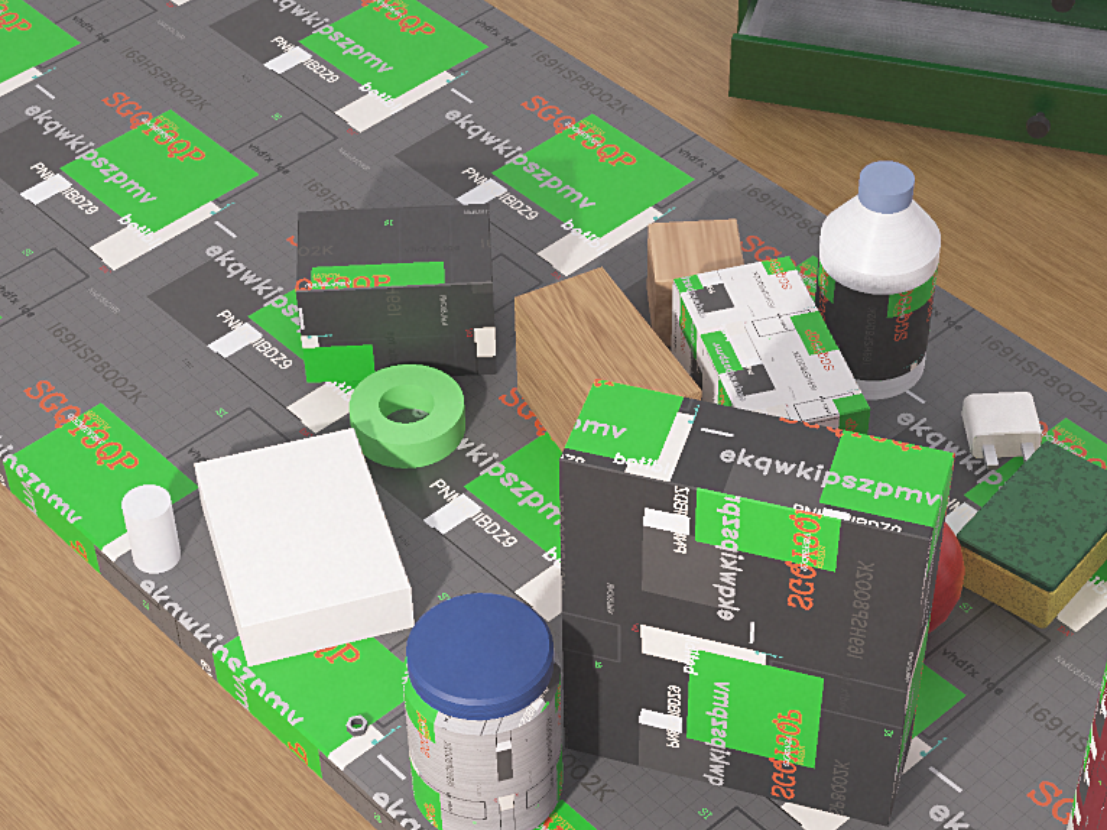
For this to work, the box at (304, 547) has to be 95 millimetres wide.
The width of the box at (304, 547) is 92 millimetres.
